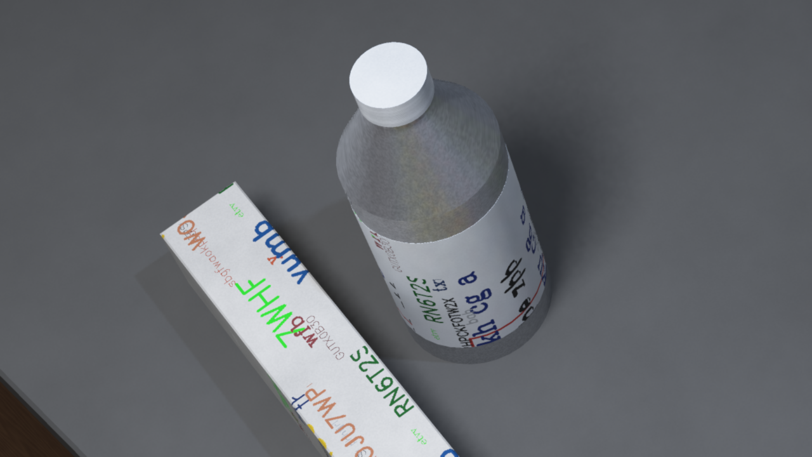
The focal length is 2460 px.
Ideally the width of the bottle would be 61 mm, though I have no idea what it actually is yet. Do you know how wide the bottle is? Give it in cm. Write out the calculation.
Depth ≈ 98.0 cm
Opposite edges: (363, 234), (513, 169)
Size in pixels = sqrt((513 - 363)^2 + (234 - 169)^2) = 163 px
Actual size = depth * size in pixels / focal length = 98.0 * 163 / 2460 = 6.5 cm
